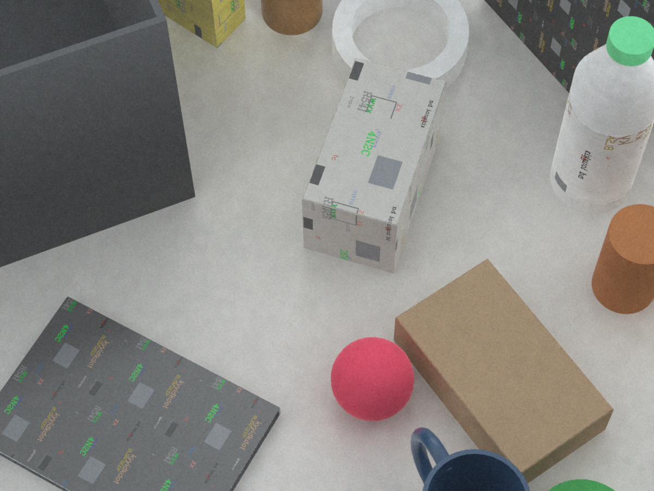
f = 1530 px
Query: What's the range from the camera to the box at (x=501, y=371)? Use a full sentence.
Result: The box at (x=501, y=371) is at a depth of 102.9 centimetres.
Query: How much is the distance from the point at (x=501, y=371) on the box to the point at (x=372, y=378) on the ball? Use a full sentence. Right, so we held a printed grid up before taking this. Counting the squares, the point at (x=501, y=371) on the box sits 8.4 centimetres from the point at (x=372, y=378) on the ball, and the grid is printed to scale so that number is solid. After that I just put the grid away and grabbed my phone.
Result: In the real scene, the point at (x=501, y=371) on the box and the point at (x=372, y=378) on the ball are separated by 8.4 centimetres, point to point.
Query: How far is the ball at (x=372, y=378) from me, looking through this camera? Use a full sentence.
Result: The z-distance from the camera to the ball at (x=372, y=378) is 94.9 centimetres.
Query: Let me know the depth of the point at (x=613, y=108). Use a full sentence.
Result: The camera sees the point at (x=613, y=108) at a depth of 95.1 centimetres.
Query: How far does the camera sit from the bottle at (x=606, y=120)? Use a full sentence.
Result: The bottle at (x=606, y=120) is at a depth of 95.8 centimetres.
